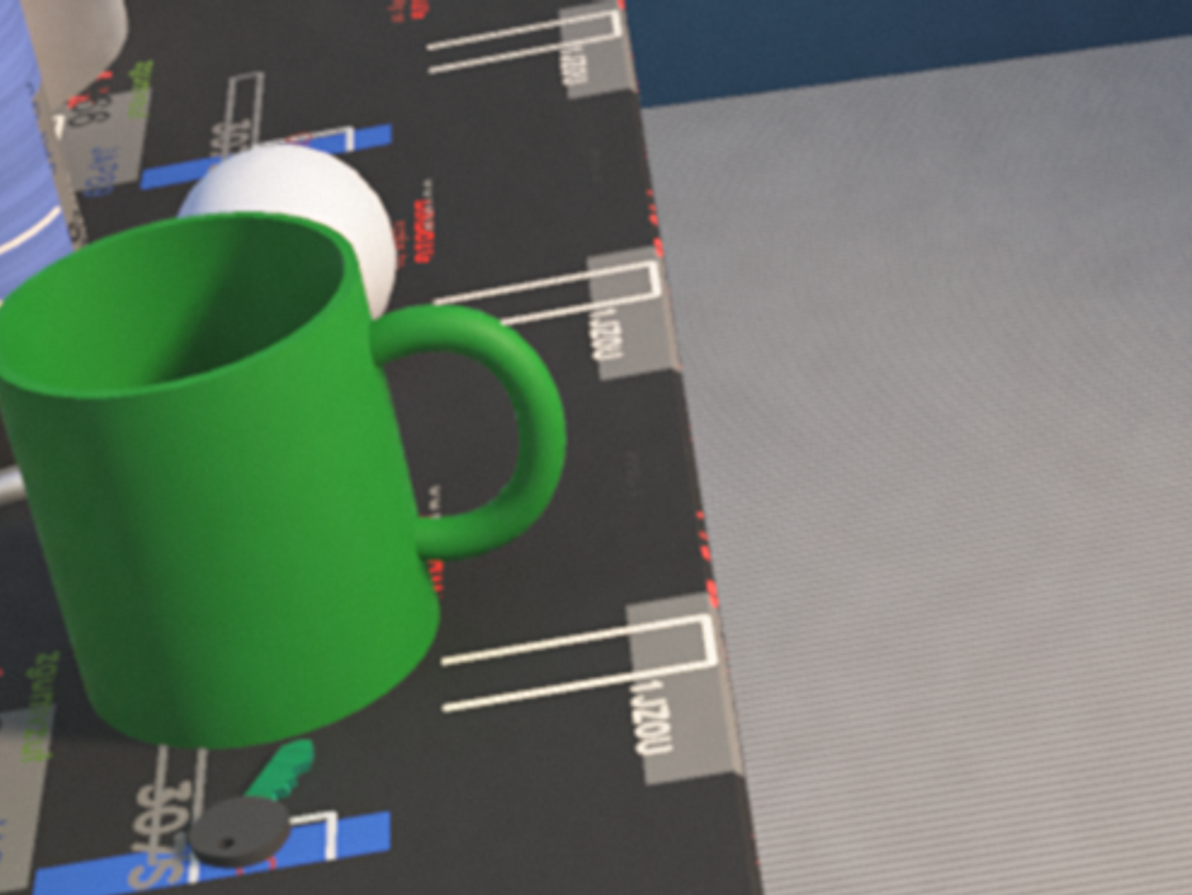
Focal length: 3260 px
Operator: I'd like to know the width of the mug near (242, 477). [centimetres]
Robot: The physical width of the mug near (242, 477) comes out to 11.4 cm.
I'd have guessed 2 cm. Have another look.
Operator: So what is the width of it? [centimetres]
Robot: The width across the mug near (242, 477) works out to 11.4 cm.
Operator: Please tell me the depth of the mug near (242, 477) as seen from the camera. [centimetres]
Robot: The range from the camera to the mug near (242, 477) is 67.1 cm.
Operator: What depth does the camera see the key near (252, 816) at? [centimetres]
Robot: The camera depth at the key near (252, 816) is 67.8 cm.
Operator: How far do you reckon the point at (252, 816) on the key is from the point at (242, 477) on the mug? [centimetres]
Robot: The distance from the point at (252, 816) on the key to the point at (242, 477) on the mug is 7 cm.
